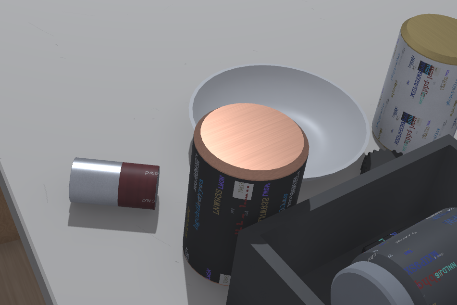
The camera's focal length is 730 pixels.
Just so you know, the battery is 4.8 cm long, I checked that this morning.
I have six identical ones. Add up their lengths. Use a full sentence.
Going by the figure you gave, it's 28.8 cm.
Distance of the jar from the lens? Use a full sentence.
The camera depth at the jar is 34.2 cm.
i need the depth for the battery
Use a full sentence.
The depth of the battery is 40.7 cm.
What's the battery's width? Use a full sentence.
The width of the battery is 2.5 cm.
